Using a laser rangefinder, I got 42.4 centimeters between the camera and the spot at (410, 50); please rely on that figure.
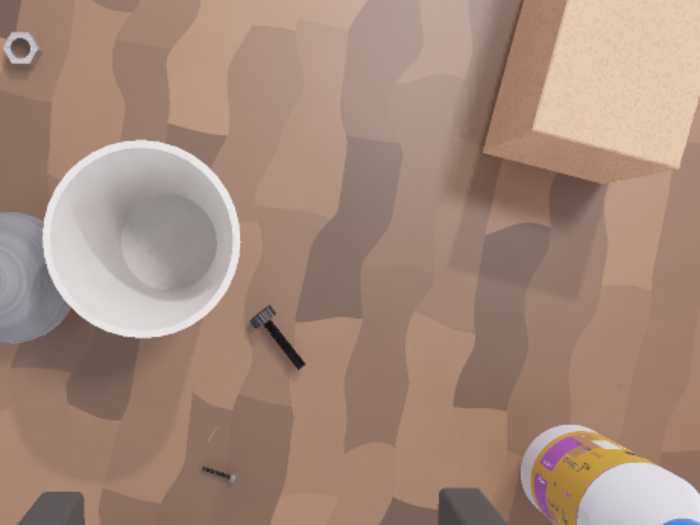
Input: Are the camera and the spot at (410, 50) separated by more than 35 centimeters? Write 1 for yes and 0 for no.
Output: 1
